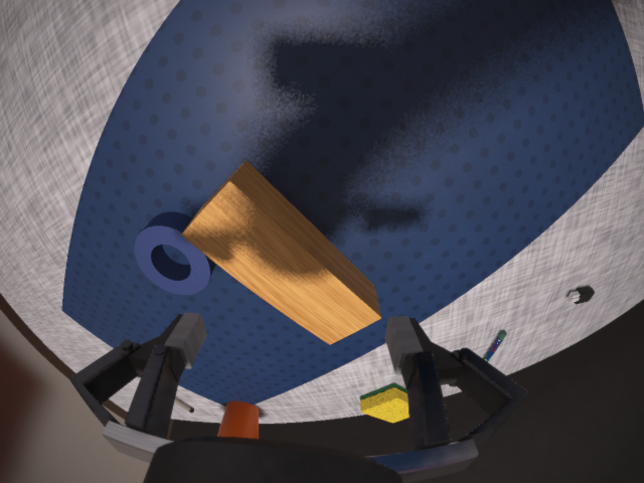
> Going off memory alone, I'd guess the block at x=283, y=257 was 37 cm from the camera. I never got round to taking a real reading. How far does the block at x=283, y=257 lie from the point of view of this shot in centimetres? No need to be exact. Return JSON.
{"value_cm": 15}
